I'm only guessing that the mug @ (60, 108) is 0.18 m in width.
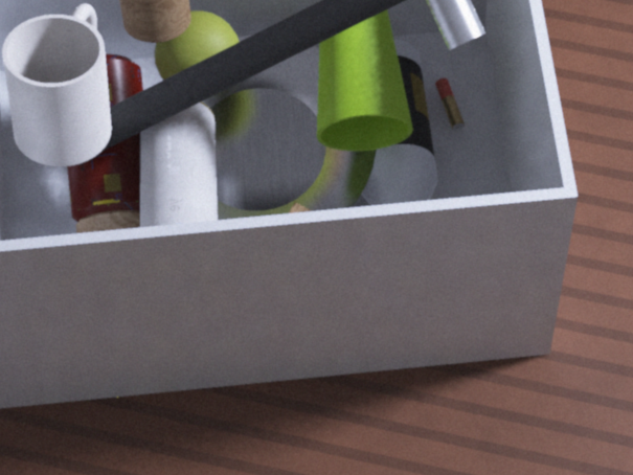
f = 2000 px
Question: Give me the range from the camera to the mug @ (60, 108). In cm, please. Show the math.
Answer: Real size ≈ 6.5 cm
Opposite edges: (9, 94), (107, 80)
Size in the image = √((107 − 9)² + (94 − 80)²) = 99 px
Depth = focal length × real size / size in the image = 2000 × 6.5 / 99 = 131.3 cm
